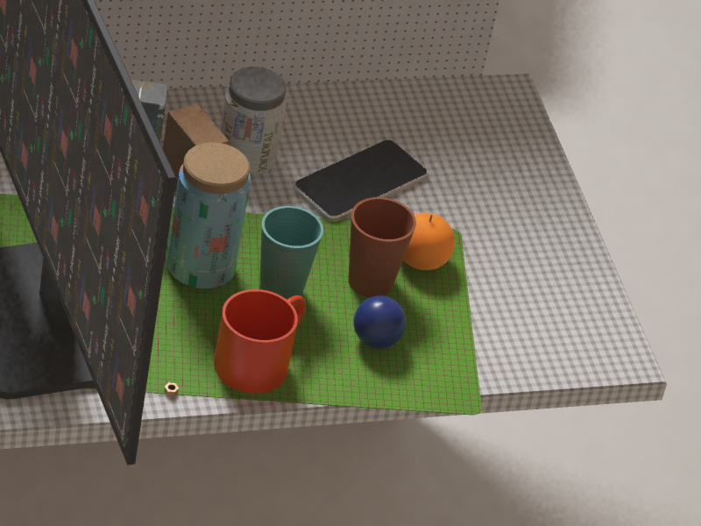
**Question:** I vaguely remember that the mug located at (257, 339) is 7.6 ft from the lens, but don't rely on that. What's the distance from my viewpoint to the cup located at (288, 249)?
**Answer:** approximately 10.3 ft

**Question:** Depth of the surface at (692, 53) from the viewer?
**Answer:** approximately 16.2 ft

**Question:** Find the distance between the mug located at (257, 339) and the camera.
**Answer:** approximately 10 ft

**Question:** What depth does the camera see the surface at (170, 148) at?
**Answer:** approximately 10.8 ft

